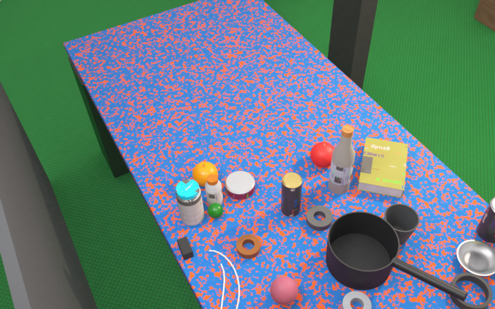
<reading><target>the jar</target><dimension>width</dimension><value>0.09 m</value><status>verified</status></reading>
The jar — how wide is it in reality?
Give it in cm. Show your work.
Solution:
True size = 9.0 cm, as given
No estimate is needed, so the answer is 9.0 cm.
